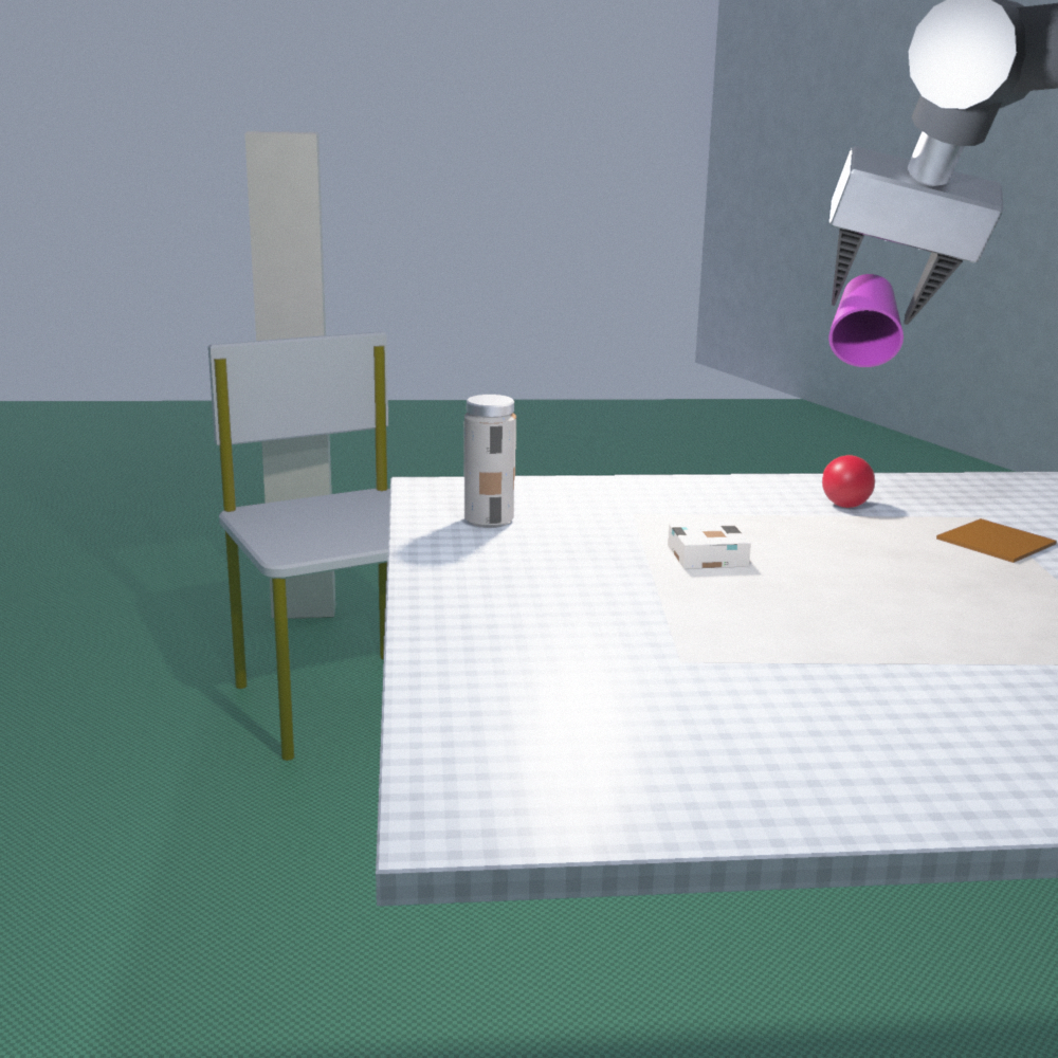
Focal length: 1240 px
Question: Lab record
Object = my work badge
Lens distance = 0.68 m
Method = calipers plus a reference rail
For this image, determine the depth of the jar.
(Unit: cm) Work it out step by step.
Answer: Real span ~ 15.8 cm
Edges: (490, 395), (490, 527)
Span in pixels = 527 - 395 = 132 px
Distance from the camera = focal length * real span / span in pixels = 1240 * 15.8 / 132 = 148.4 cm
